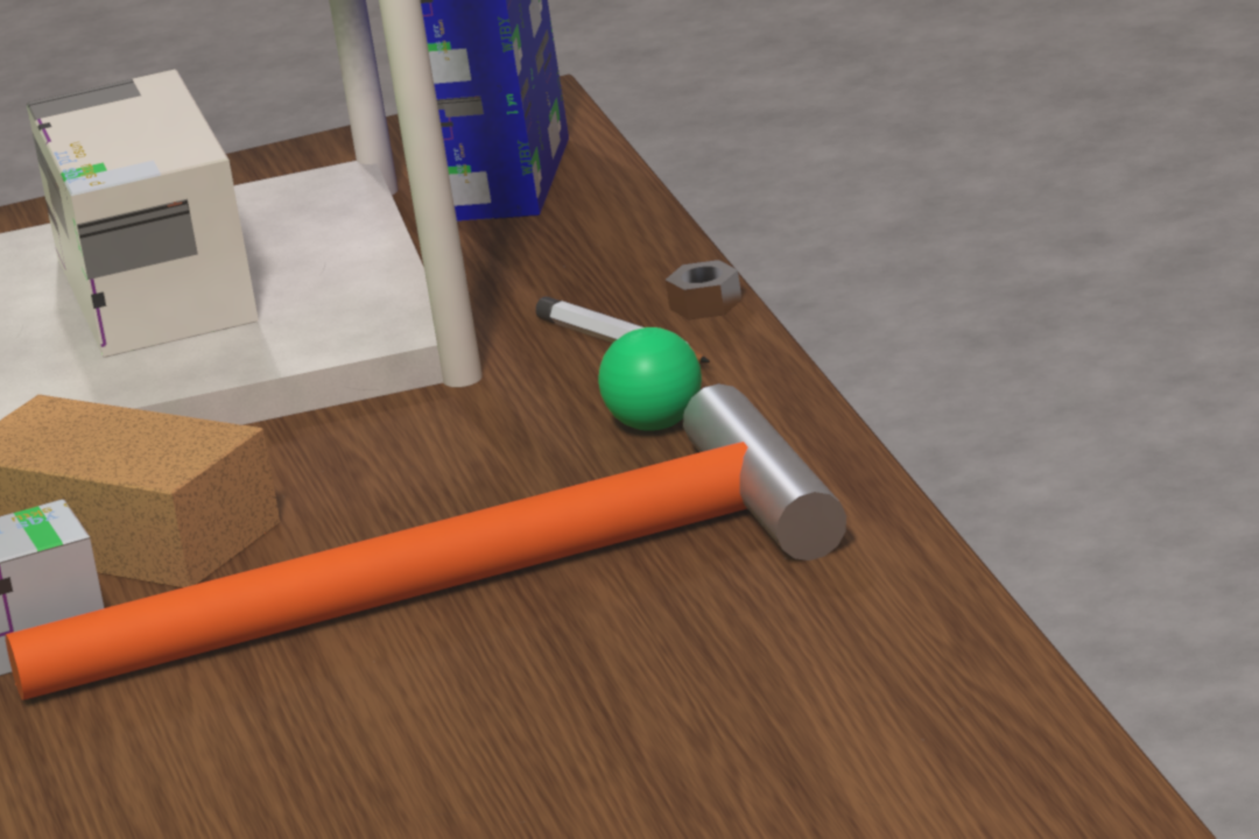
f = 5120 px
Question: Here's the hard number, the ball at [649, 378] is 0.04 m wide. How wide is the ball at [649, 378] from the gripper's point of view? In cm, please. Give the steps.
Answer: Physical size ~ 4.0 cm (from the question)
There's nothing to calculate: the width is 4.0 cm.
